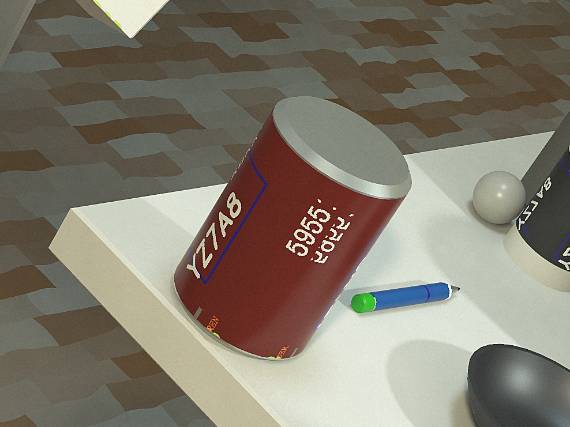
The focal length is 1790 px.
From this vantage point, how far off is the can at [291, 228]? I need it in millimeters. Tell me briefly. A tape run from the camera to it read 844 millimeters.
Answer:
The camera is separated from the can at [291, 228] by 844 millimeters.
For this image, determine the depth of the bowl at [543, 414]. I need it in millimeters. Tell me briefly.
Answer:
The range from the camera to the bowl at [543, 414] is 976 millimeters.
